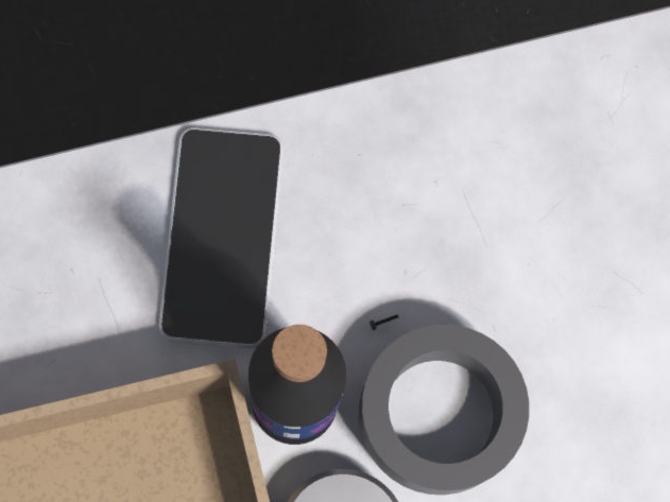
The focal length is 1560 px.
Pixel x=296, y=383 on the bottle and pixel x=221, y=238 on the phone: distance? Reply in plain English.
Measured in 3D, the distance from pixel x=296, y=383 on the bottle to pixel x=221, y=238 on the phone is 241 mm.

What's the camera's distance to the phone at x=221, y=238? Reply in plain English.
The phone at x=221, y=238 has a depth from the camera of 1097 mm.

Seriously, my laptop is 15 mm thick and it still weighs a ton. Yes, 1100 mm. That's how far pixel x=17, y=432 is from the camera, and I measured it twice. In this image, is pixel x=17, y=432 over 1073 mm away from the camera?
yes

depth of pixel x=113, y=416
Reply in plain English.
Along the camera's viewing axis, pixel x=113, y=416 is 1132 mm out.

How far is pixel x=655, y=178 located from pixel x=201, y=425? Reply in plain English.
Straight-line distance, pixel x=655, y=178 to pixel x=201, y=425: 389 mm.

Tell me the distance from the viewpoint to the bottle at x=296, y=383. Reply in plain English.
The bottle at x=296, y=383 is at a depth of 929 mm.

